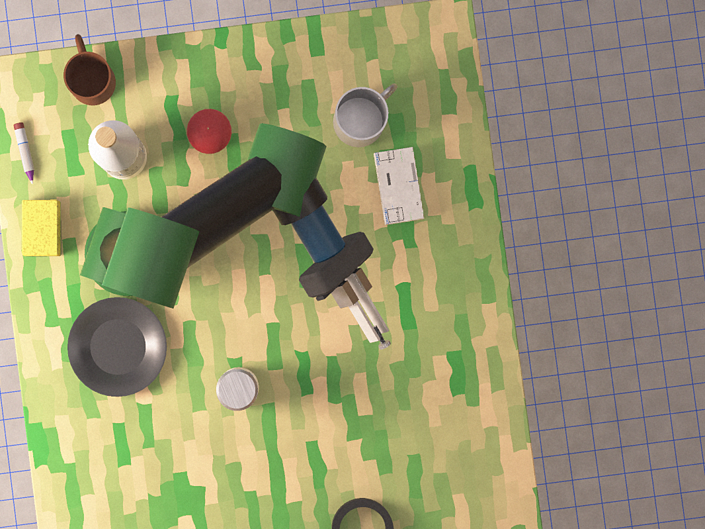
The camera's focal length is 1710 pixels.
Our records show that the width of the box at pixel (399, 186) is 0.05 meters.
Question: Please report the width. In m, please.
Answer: 0.05 meters

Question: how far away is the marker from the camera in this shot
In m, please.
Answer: roughly 2.16 meters

